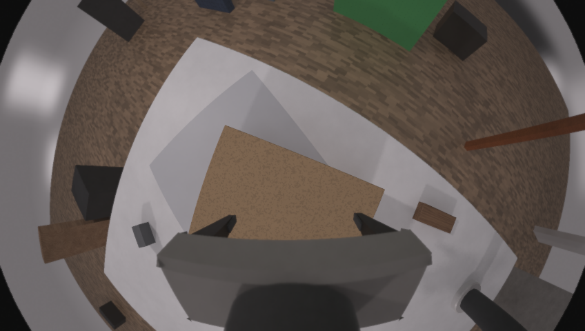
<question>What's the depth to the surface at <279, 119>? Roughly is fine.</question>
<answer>0.31 metres</answer>
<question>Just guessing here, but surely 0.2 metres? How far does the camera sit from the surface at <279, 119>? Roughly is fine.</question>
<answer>0.31 metres</answer>
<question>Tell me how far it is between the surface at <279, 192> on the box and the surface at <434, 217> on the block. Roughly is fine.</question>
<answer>0.26 metres</answer>
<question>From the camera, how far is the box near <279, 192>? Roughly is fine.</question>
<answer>0.23 metres</answer>
